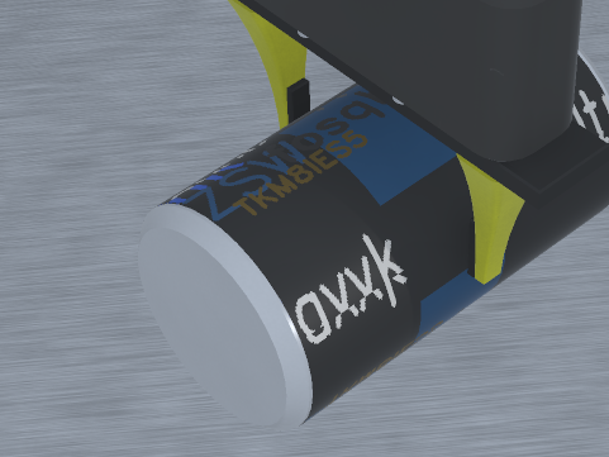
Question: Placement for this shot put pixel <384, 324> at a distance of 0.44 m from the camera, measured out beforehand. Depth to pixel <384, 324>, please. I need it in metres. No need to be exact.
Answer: 0.44 m

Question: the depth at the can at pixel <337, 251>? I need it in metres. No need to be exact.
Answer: Approx. 0.43 m

